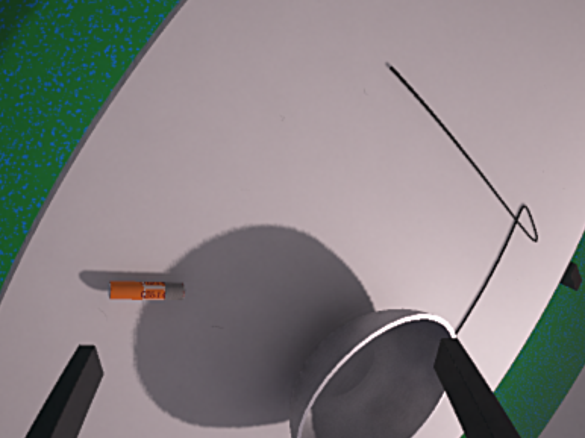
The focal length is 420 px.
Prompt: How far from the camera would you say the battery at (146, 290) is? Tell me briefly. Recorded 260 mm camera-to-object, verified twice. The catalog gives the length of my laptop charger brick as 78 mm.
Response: Relative to the camera, the battery at (146, 290) sits at a depth of 260 mm.

